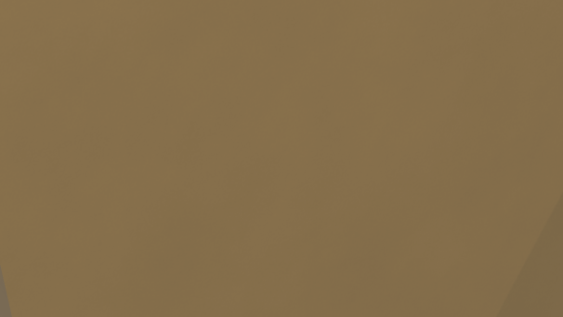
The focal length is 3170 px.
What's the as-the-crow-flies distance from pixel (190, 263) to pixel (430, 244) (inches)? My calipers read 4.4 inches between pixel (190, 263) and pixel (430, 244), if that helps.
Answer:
4.4 inches
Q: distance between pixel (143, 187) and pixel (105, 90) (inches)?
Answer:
1.9 inches
